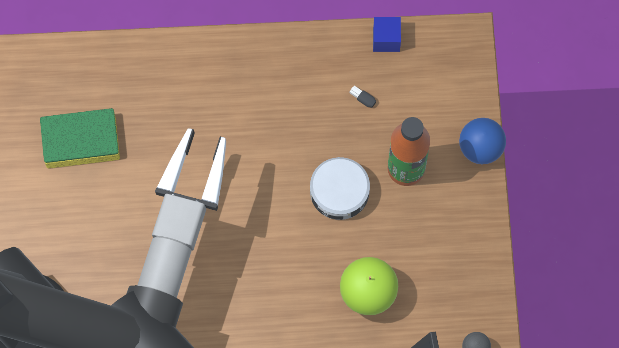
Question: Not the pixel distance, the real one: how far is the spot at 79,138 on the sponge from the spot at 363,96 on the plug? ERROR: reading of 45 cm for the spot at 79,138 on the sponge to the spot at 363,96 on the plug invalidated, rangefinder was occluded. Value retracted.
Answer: 41 cm

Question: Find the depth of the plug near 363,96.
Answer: 303 cm

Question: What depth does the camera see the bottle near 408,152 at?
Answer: 287 cm

